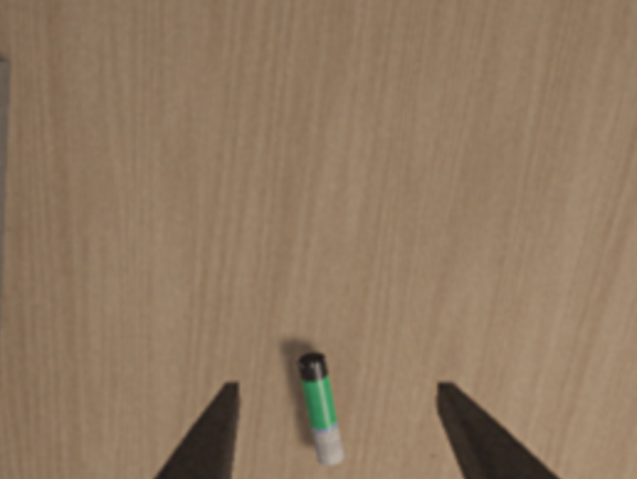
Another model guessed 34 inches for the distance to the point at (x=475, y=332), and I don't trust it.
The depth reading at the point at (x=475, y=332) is 10 inches.
